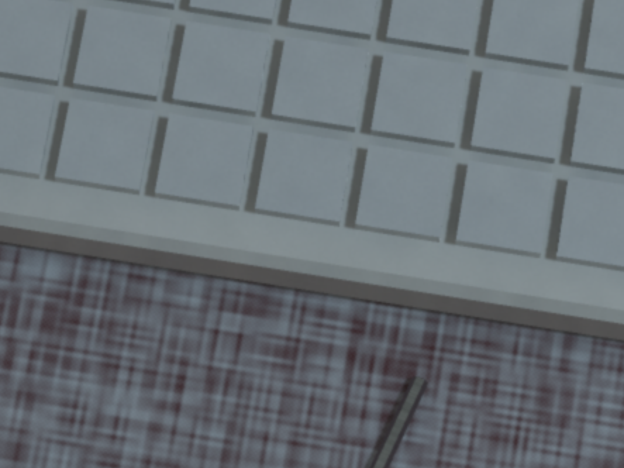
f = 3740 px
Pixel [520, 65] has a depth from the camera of 71.1 cm.
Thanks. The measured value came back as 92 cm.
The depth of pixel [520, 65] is 92 cm.
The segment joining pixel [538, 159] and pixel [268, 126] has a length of 6.7 cm.
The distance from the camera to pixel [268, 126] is 91.4 cm.
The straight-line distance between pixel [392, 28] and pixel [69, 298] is 10.3 cm.
